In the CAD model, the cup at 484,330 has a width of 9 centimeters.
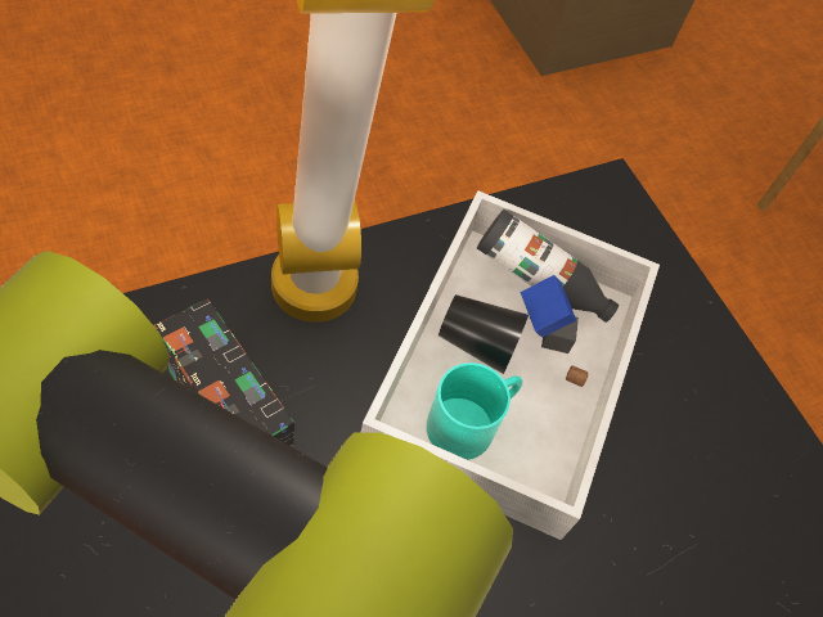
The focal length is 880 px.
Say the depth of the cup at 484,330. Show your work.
Actual size = 9.0 cm (from the question)
Edge pixels: (447, 315), (516, 344)
Apparent size = sqrt((516 - 447)^2 + (344 - 315)^2) = 75 px
Depth = focal length * actual size / apparent size = 880 * 9.0 / 75 = 105.6 cm
